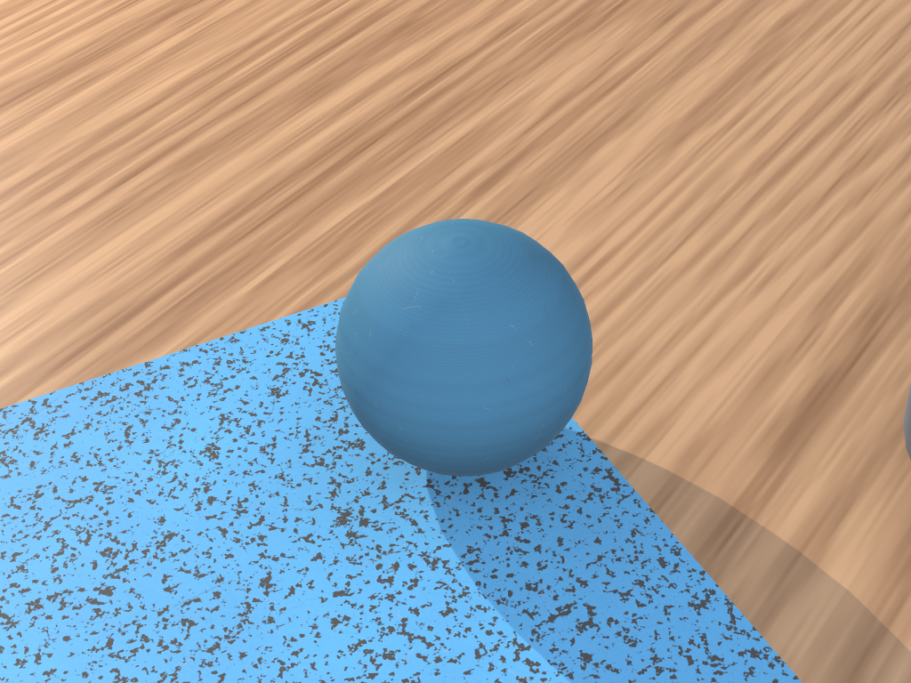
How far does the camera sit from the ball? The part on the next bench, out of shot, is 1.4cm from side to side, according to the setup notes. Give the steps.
Real size ≈ 5.5 cm
Edge pixels: (373, 438), (554, 257)
Size in the image = √((554 - 373)² + (438 - 257)²) = 256 px
Focal length ≈ 1450 px
Depth = focal length × real size / size in the image = 1450 × 5.5 / 256 = 31.2 cm
